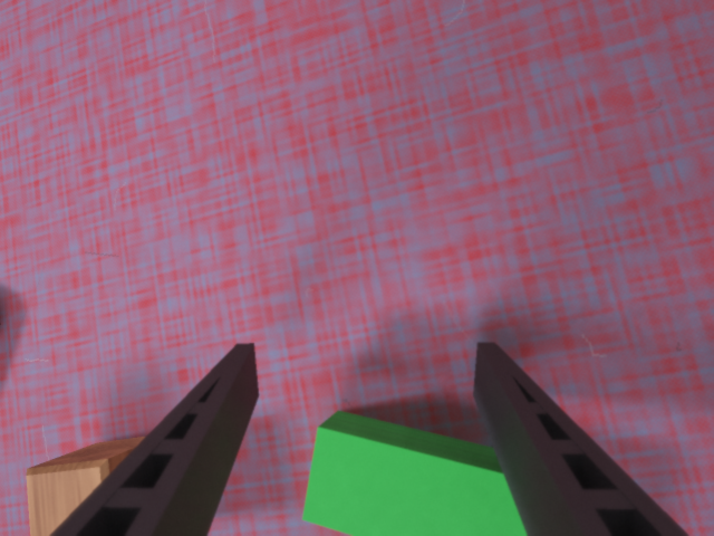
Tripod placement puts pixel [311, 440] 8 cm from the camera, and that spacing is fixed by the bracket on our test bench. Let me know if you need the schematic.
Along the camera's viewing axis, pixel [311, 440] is 8 cm out.
